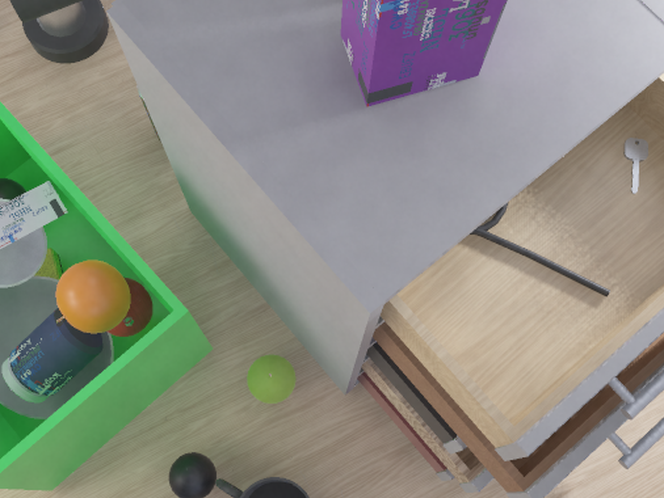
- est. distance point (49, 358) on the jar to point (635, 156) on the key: 666 mm
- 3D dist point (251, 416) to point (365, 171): 506 mm
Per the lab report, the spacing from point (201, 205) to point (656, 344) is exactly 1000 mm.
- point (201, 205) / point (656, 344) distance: 1000 mm
